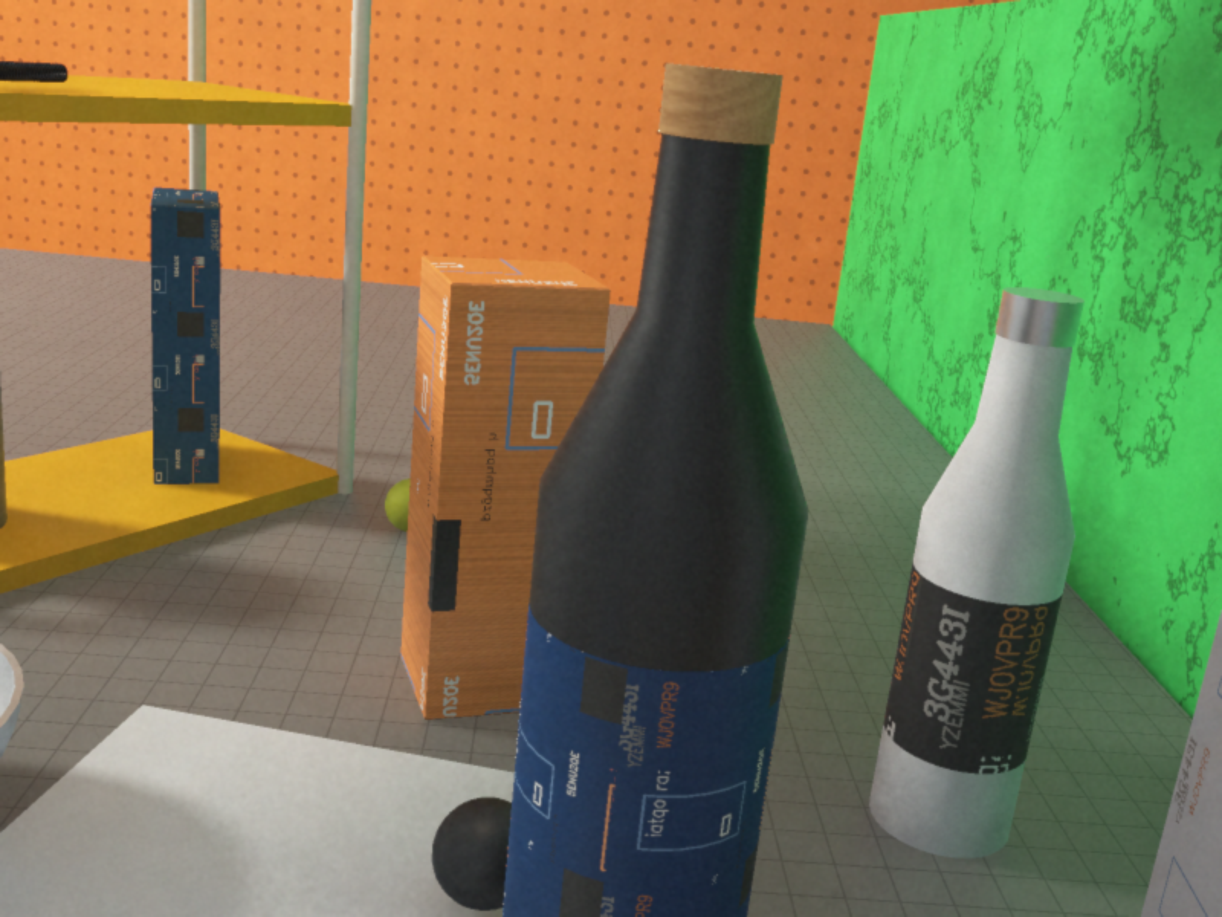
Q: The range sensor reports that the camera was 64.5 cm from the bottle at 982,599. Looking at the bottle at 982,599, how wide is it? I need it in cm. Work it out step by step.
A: Depth = 64.5 cm (your figure)
Endpoints: (914, 555), (1062, 587)
Apparent size = √((1062 − 914)² + (587 − 555)²) = 151 px
Focal length ≈ 1280 px
Actual size = depth × apparent size ÷ focal length = 64.5 × 151 ÷ 1280 = 7.6 cm
